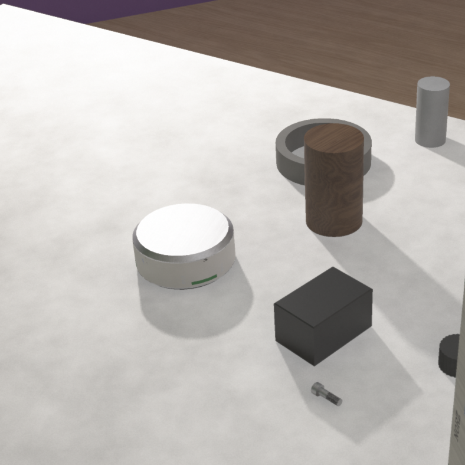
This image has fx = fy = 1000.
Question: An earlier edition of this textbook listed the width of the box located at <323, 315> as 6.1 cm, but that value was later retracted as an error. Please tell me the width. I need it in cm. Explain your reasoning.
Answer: Distance from the camera: about 76.9 cm
Opposite edges: (303, 285), (345, 345)
Size in the image = sqrt((345 - 303)^2 + (345 - 285)^2) = 73 px
Actual size = distance from the camera * size in the image / focal length = 76.9 * 73 / 1000 = 5.6 cm
